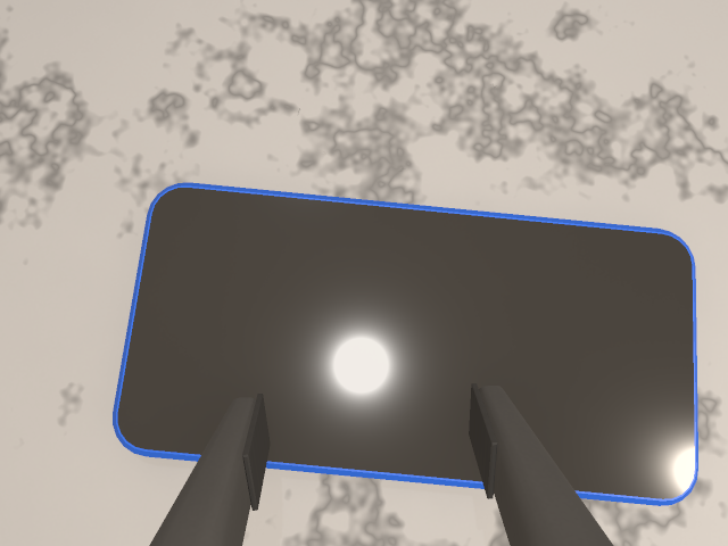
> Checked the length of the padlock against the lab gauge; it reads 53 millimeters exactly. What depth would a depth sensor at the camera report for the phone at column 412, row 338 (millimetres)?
139 millimeters
